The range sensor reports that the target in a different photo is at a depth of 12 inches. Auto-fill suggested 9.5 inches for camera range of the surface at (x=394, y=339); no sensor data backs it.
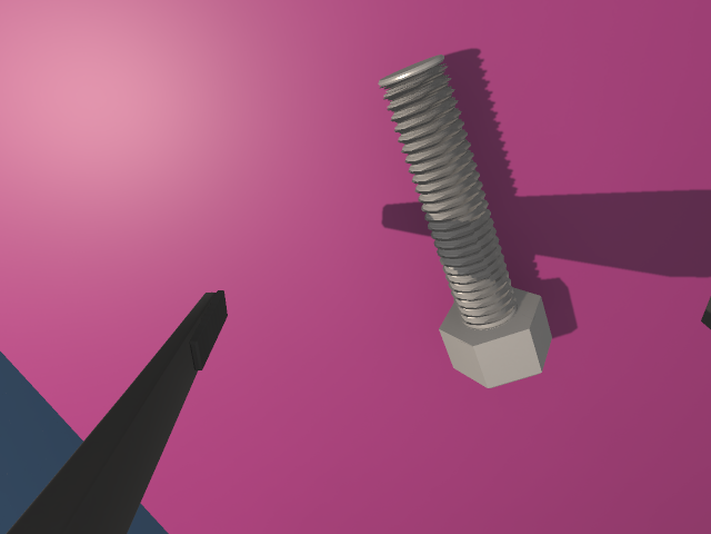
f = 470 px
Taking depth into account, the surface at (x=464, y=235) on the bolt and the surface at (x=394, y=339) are 2.4 inches apart.
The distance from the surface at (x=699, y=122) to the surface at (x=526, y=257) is 2.6 inches.
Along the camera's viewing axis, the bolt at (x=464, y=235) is 5.6 inches out.
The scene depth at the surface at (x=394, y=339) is 7.3 inches.
